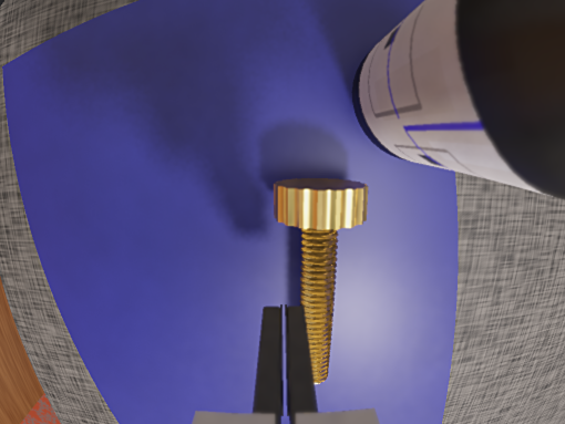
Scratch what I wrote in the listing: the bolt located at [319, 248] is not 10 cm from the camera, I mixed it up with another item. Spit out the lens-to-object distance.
13.1 cm.

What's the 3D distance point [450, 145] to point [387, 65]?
It's about 3.5 cm.

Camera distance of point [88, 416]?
I'd estimate 19.1 cm.

